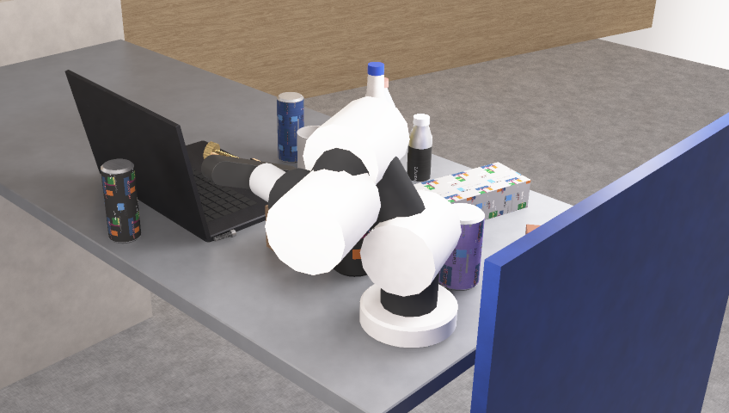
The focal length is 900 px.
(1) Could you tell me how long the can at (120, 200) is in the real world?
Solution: 0.14 m
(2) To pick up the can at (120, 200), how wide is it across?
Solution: 0.05 m
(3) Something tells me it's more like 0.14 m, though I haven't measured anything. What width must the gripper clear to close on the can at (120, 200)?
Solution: 0.05 m
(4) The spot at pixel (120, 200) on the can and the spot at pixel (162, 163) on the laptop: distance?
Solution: 0.09 m
